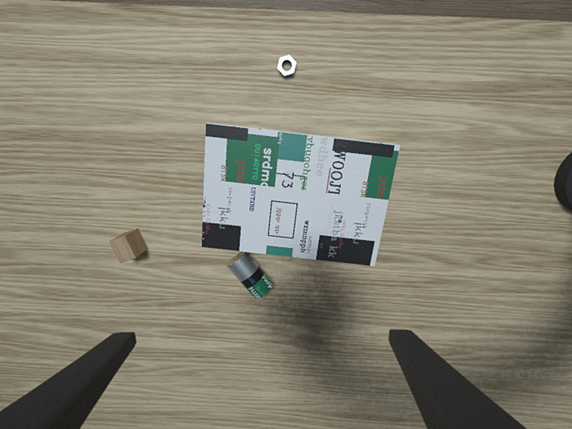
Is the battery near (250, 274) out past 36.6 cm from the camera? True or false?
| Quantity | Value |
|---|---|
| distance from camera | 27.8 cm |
False.
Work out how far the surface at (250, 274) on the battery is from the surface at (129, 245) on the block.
11.5 cm.
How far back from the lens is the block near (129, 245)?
27 cm.
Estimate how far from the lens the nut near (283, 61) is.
24.4 cm.
